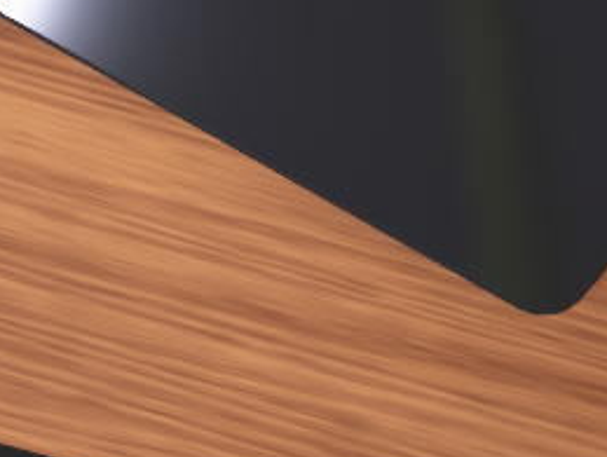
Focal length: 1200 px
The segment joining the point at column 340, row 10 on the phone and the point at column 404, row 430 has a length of 11.4 cm.
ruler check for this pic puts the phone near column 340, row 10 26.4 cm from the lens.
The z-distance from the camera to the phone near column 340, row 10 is 26.4 cm.
